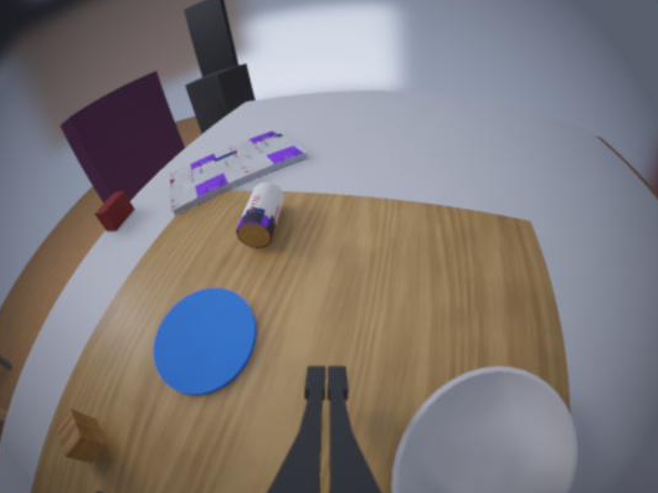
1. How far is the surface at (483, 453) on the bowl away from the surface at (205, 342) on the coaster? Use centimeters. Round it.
20 centimetres
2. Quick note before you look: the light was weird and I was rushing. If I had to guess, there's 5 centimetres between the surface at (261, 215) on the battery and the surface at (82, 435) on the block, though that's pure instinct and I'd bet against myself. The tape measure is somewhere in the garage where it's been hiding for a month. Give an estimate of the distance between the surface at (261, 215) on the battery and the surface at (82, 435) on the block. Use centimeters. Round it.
23 centimetres
